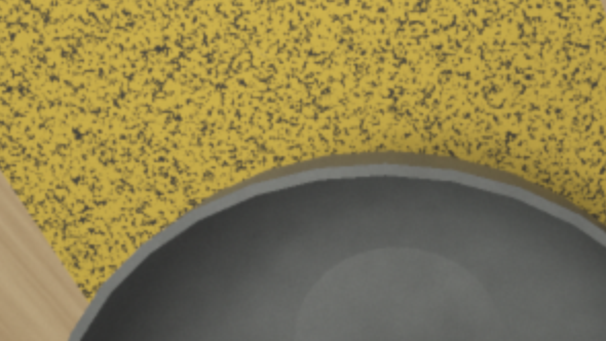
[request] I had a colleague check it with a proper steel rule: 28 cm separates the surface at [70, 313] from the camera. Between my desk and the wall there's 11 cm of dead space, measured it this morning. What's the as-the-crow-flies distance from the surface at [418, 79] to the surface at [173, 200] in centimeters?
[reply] roughly 8.7 cm
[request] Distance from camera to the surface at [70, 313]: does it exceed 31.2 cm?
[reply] no
